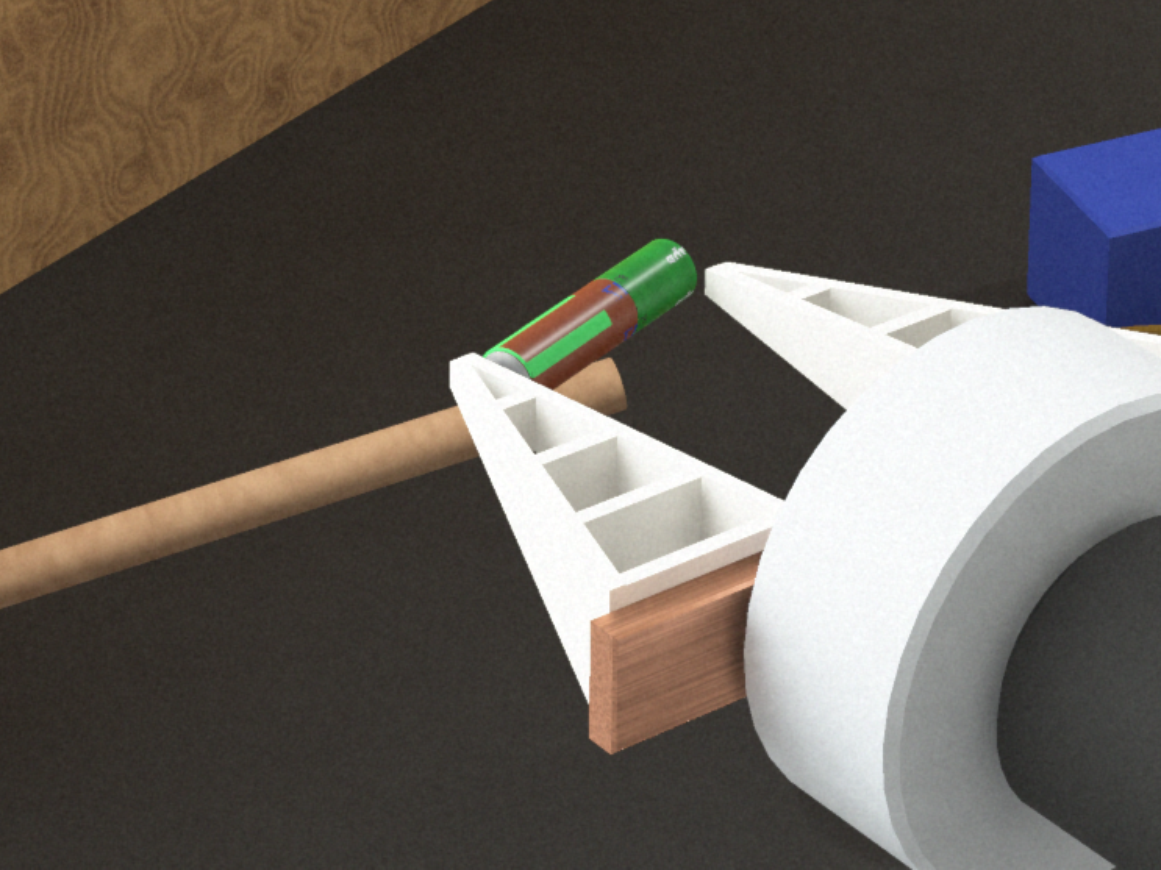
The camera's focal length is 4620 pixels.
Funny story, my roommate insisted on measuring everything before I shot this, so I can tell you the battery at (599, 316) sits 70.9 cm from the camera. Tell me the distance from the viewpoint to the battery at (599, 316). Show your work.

Distance: about 70.9 cm, as given
So the depth is 70.9 cm.
